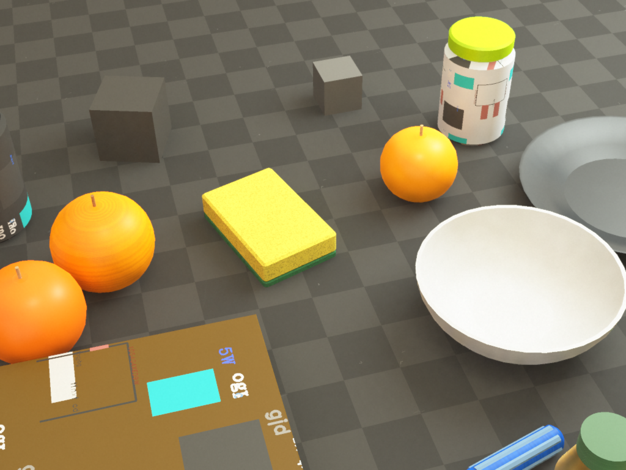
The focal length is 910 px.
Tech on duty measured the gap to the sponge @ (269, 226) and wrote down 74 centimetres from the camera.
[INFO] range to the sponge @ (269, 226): 74 centimetres.
